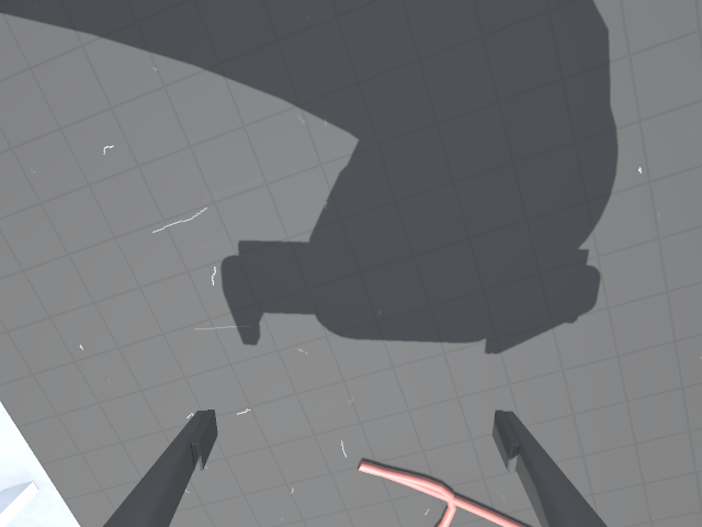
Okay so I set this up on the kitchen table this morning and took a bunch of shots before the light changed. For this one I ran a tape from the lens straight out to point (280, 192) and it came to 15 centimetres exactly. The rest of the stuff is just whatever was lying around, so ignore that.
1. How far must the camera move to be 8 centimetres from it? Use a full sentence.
That would be 7 centimetres.
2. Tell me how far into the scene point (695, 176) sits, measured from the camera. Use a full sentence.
Seen from the camera, point (695, 176) lies at a depth of 14.1 centimetres.
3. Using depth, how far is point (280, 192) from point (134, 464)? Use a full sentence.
Point (280, 192) and point (134, 464) are 13.6 centimetres apart.
